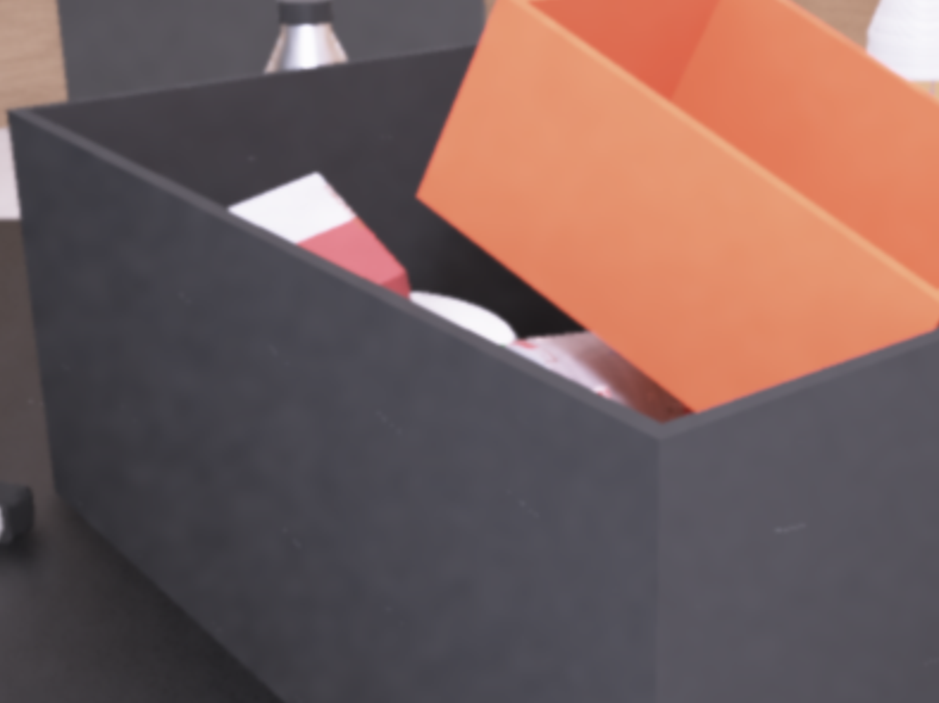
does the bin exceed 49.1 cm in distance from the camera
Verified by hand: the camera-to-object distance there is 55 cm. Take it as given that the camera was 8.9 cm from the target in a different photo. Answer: yes
